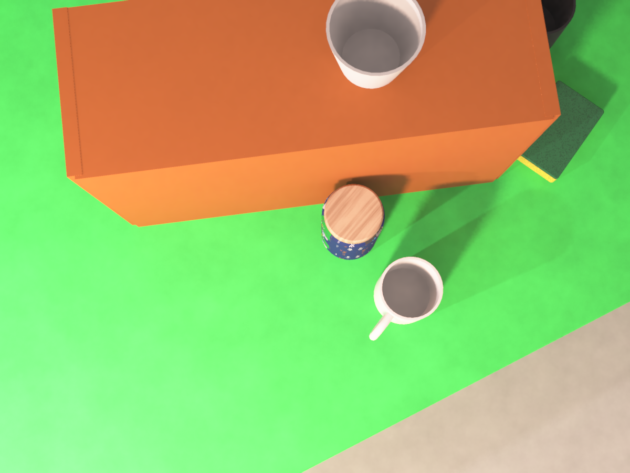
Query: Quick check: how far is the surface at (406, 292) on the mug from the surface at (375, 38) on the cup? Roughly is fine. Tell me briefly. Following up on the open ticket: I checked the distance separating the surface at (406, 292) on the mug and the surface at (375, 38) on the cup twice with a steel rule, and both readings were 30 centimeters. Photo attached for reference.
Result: 30 centimeters
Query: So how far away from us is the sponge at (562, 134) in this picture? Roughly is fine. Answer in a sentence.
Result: That's 88 centimeters.
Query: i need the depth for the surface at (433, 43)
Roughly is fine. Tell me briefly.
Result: 67 centimeters.
